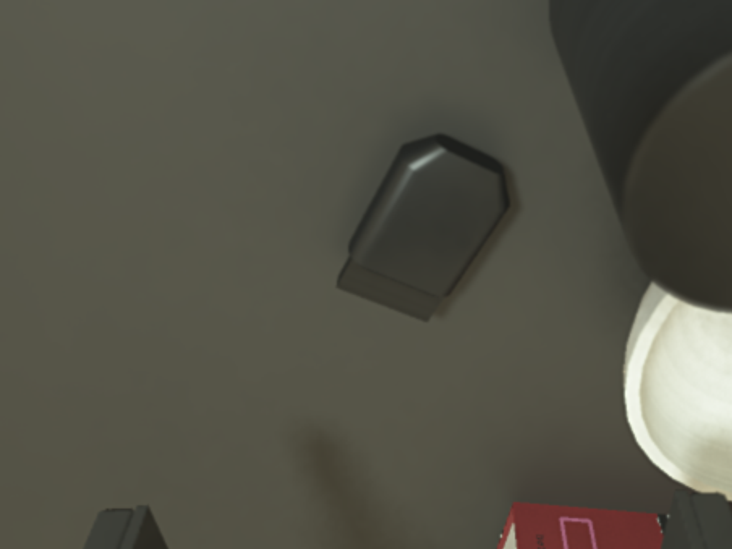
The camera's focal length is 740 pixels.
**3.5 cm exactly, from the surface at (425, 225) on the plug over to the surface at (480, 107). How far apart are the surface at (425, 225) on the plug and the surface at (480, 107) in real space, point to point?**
3.5 cm

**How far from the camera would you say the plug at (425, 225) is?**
20.2 cm.

